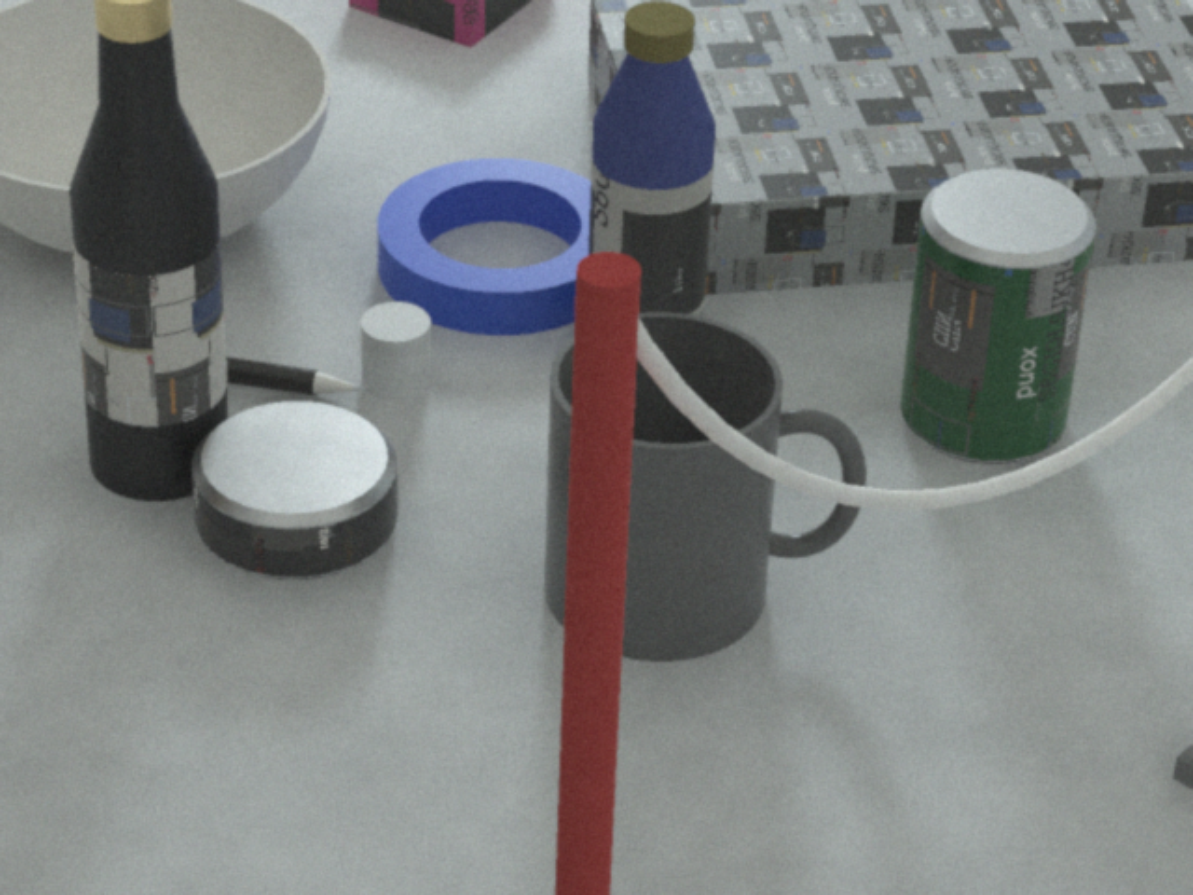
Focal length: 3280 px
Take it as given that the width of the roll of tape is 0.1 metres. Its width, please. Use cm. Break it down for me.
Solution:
True size ≈ 10.0 cm (your figure)
No estimate is needed, so the answer is 10.0 cm.
